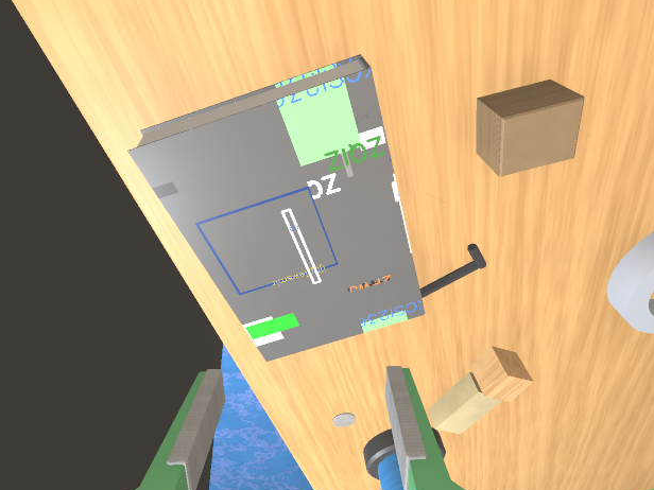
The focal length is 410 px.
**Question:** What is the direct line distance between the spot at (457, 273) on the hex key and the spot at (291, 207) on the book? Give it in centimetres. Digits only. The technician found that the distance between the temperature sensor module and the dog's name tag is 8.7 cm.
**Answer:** 14.7

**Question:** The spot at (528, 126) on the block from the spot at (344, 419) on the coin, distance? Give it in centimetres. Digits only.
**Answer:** 32.6

